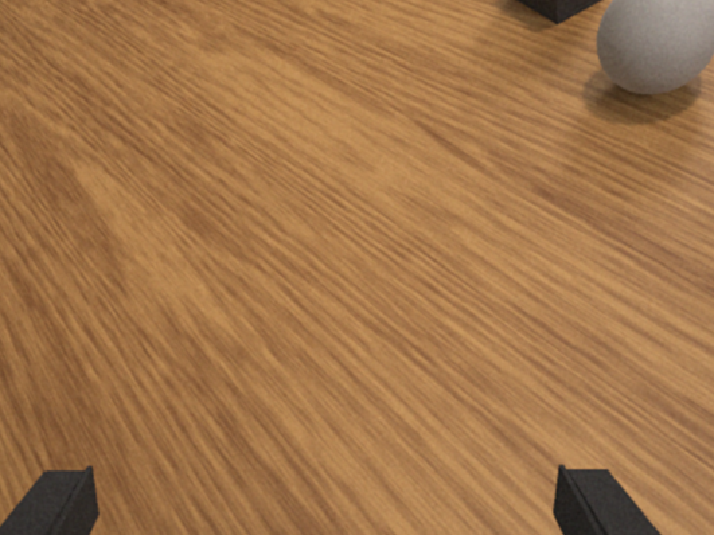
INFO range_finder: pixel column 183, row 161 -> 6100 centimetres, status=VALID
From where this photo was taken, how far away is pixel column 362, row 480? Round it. approximately 21 centimetres
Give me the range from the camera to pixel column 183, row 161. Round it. It looks closer to 34 centimetres, so I'd double-check that 6100 centimetres.
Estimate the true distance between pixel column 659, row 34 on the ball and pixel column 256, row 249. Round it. approximately 17 centimetres
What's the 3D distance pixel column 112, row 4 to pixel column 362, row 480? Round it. approximately 40 centimetres
